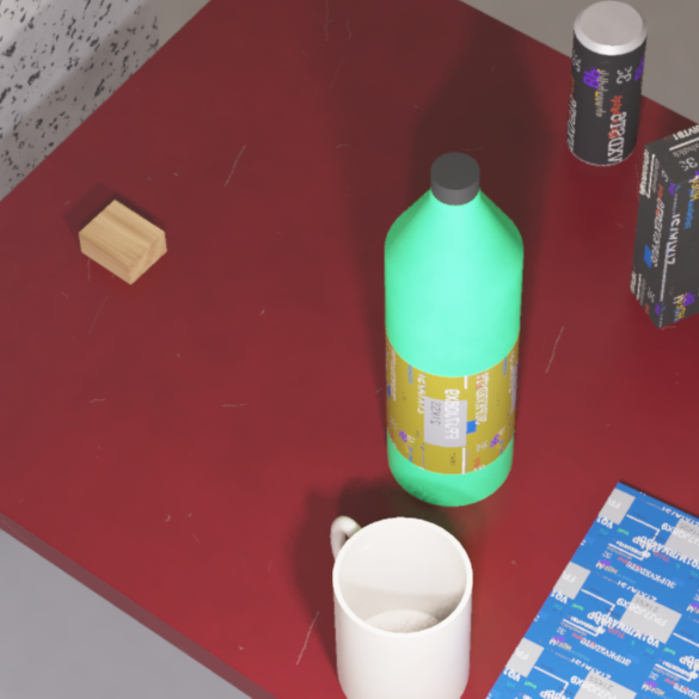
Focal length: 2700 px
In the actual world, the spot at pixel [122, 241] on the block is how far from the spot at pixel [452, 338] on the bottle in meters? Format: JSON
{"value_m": 0.37}

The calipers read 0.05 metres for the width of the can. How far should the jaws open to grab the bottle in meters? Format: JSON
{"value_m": 0.08}

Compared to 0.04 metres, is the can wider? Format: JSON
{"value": true}

